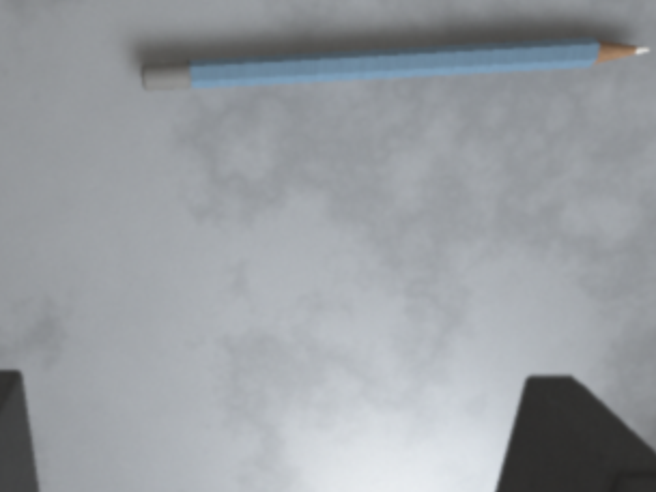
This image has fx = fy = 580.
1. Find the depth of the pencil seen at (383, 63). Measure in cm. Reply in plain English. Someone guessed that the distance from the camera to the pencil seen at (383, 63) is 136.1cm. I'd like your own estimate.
18.2cm or so.
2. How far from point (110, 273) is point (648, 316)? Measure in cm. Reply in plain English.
Estimated: 18.7cm.
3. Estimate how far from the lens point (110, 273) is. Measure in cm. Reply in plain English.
Somewhere near 19cm.
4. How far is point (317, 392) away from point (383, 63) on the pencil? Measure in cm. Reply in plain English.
Around 11.4cm.
